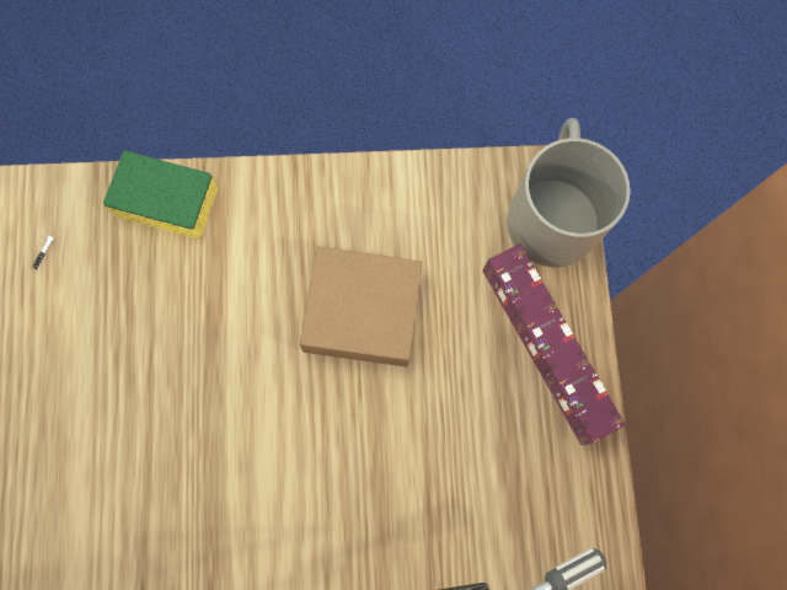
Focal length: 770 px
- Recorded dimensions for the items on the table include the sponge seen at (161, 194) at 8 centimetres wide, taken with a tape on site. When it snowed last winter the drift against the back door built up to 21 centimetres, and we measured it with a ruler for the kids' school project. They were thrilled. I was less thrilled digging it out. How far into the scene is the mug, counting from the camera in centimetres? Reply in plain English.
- The camera is 99 cm from the mug.
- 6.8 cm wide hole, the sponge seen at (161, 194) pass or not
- No.
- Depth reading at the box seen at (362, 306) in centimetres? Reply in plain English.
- That's 89.8 cm.
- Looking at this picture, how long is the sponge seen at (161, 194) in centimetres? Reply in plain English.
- It's 12.2 cm long.
